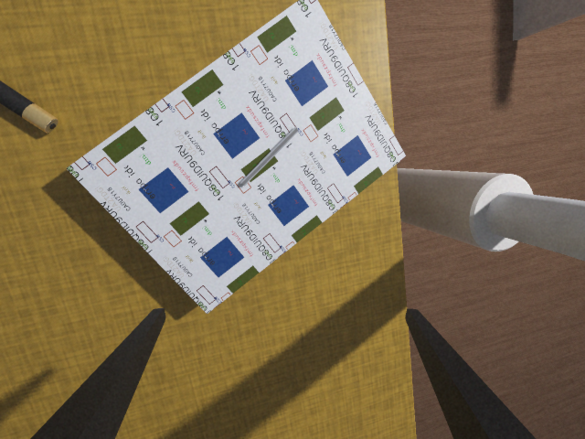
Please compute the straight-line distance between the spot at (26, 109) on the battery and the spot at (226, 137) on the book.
A straight line from the spot at (26, 109) on the battery to the spot at (226, 137) on the book would be 14.8 centimeters long.
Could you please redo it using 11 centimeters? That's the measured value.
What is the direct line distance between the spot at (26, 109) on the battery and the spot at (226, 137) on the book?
The spot at (26, 109) on the battery and the spot at (226, 137) on the book are 11 centimeters apart.
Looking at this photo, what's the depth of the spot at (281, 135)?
Seen from the camera, the spot at (281, 135) lies at a depth of 19.5 centimeters.
